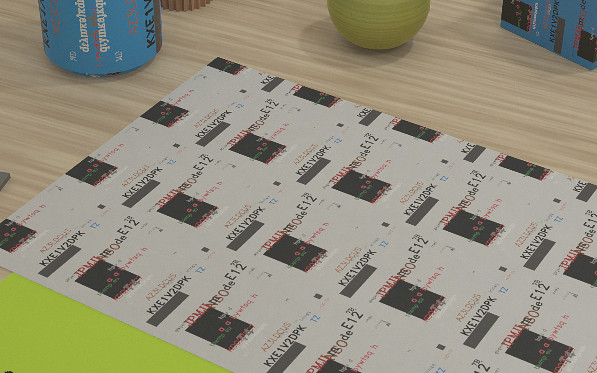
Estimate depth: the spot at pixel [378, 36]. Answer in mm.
Roughly 779 mm.
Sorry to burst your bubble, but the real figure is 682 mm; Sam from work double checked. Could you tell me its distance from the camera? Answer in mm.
682 mm.
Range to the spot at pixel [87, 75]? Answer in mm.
Roughly 679 mm.
